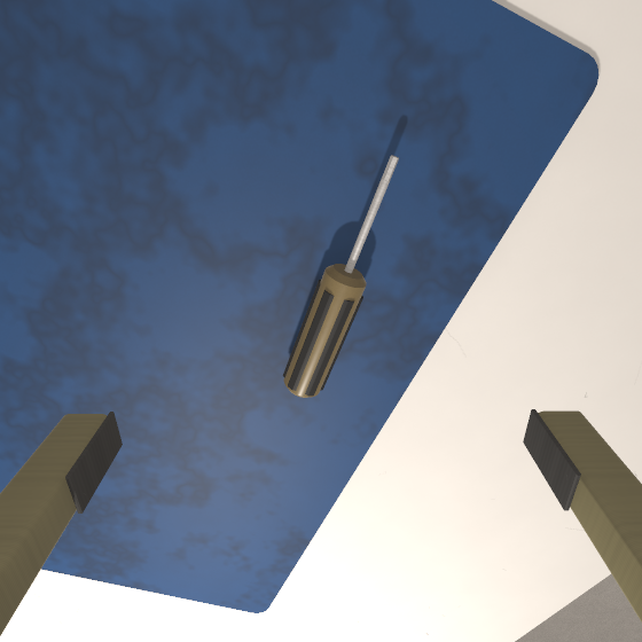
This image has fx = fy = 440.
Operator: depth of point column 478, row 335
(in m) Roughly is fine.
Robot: 0.24 m
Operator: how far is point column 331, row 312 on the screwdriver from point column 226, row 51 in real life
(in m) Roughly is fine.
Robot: 0.12 m
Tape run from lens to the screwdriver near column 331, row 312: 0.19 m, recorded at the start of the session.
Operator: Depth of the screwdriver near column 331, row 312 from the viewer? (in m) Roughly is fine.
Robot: 0.19 m
